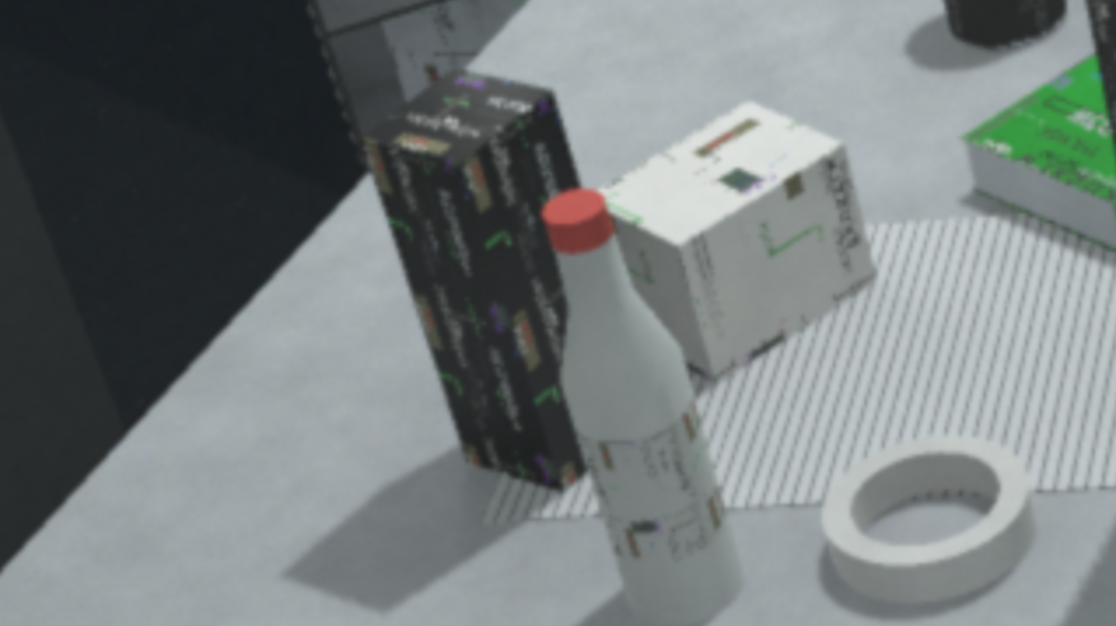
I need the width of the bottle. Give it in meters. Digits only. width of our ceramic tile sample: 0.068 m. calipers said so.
0.06
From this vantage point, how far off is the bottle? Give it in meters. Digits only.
1.71
